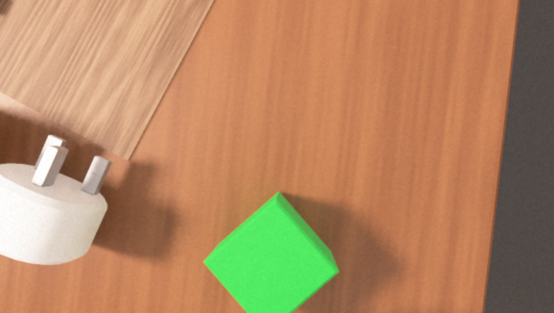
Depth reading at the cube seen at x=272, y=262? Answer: 15.4 centimeters
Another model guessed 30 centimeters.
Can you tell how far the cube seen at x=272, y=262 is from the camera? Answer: 15.4 centimeters
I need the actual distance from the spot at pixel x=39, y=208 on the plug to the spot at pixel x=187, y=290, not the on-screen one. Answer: 7.4 centimeters
